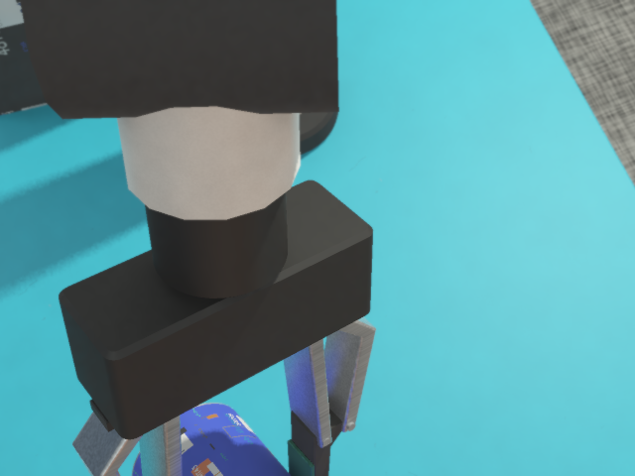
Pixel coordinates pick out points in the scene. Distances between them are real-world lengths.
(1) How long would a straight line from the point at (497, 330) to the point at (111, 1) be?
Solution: approx. 65.6 centimeters
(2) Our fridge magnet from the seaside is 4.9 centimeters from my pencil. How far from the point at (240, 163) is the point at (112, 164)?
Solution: approx. 64.7 centimeters
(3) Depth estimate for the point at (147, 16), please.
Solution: approx. 28.8 centimeters
